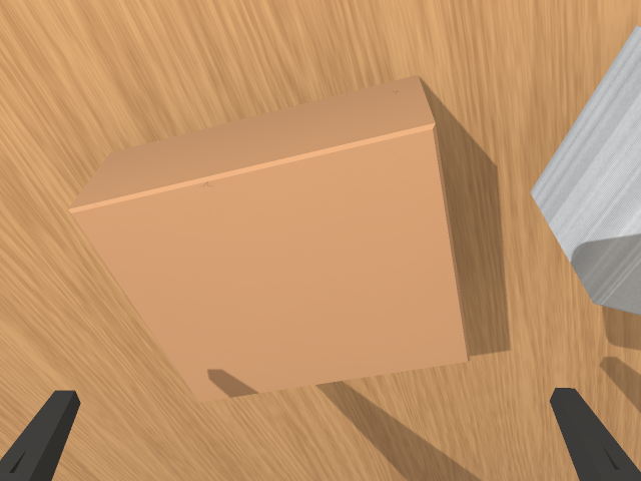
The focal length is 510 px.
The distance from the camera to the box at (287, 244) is 12.3 cm.
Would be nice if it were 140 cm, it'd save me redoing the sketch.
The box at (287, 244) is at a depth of 12.3 cm.
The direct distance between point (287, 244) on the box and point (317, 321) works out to 2.7 cm.
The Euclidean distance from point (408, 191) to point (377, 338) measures 4.7 cm.
